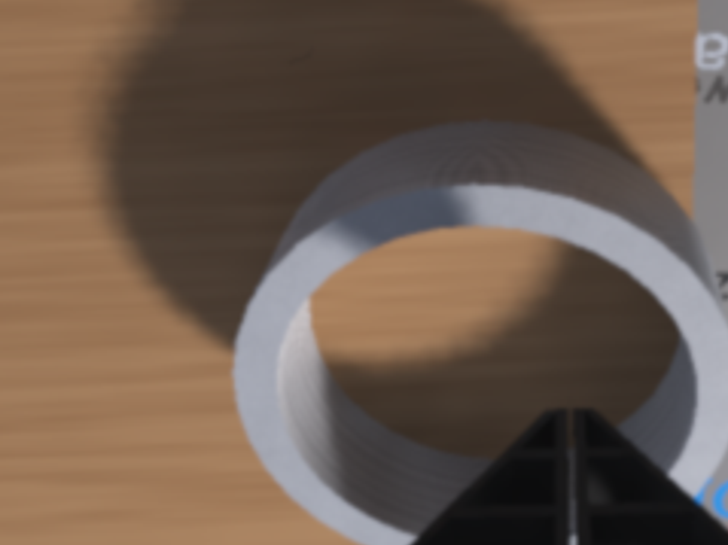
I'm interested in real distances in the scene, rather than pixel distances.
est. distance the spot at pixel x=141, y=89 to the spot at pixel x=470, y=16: 0.06 m
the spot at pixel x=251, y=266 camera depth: 0.191 m
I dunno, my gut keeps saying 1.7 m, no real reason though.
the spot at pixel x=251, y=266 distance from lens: 0.191 m
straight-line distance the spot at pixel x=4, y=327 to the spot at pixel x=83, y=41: 0.069 m
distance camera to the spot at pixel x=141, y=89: 0.173 m
